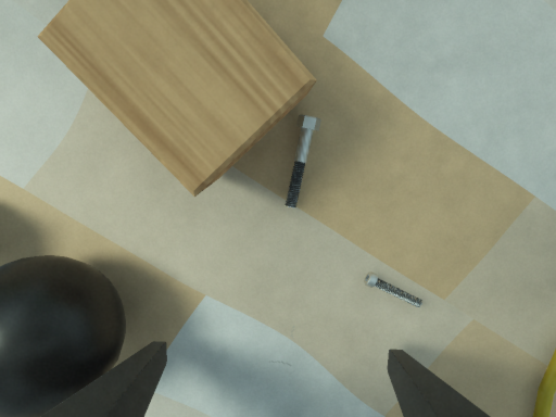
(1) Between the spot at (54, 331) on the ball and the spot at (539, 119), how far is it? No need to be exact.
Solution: 19 cm
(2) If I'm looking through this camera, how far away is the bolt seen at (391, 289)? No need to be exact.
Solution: 16 cm
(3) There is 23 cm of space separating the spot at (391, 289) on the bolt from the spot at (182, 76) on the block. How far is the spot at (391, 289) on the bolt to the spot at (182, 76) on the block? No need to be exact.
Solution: 23 cm
